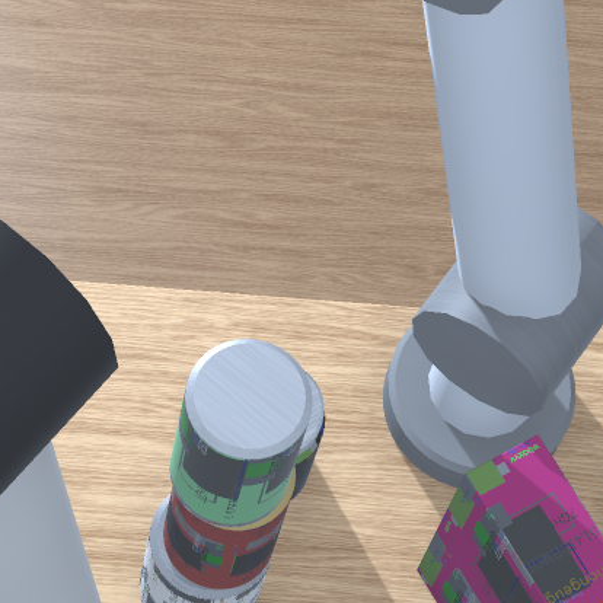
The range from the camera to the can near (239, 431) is 1.5 meters.
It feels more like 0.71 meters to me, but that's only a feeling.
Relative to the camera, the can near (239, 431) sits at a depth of 1.5 meters.
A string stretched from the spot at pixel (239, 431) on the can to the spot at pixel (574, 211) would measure 0.26 meters.
